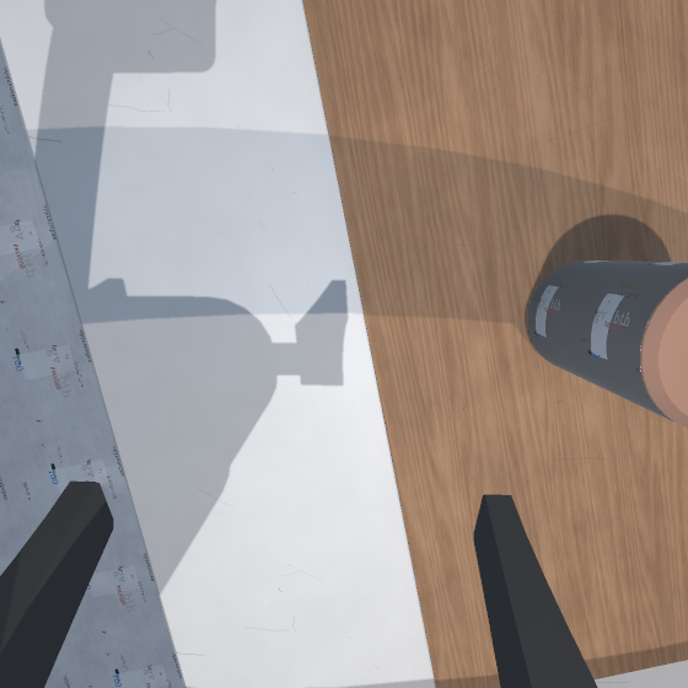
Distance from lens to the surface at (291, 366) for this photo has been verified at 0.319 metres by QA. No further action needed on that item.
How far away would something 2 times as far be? 0.638 metres
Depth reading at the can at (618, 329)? around 0.218 metres
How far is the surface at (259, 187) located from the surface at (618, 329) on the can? around 0.2 metres
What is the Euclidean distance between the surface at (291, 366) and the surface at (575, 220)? around 0.188 metres
